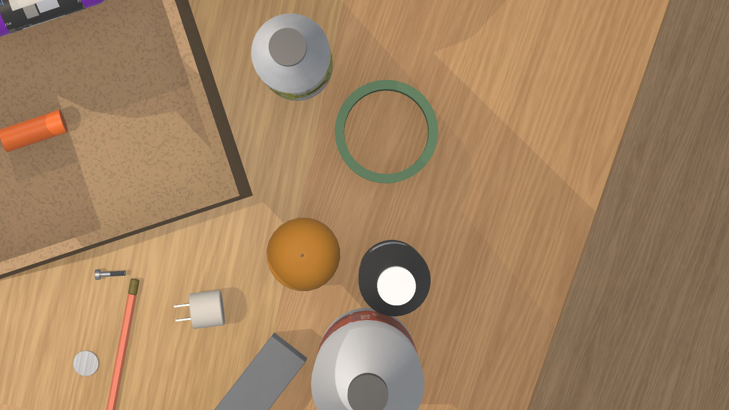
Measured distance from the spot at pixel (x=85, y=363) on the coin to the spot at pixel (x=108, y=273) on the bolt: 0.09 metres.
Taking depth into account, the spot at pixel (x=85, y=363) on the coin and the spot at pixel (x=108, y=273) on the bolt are 0.09 metres apart.
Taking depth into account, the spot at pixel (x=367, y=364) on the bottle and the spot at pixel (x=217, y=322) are 0.31 metres apart.
